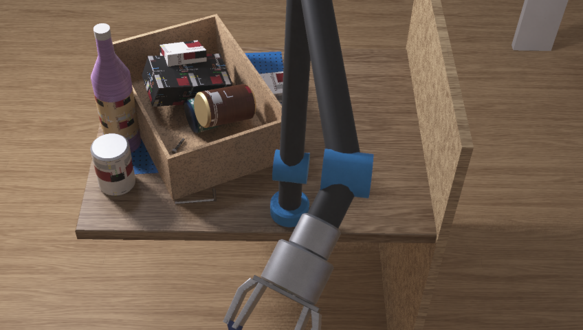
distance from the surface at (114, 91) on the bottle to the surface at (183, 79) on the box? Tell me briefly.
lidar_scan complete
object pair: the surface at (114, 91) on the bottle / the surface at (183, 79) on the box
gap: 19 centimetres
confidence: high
Straight line: 19 centimetres.
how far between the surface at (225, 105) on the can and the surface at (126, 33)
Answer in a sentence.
I get 156.4 centimetres.
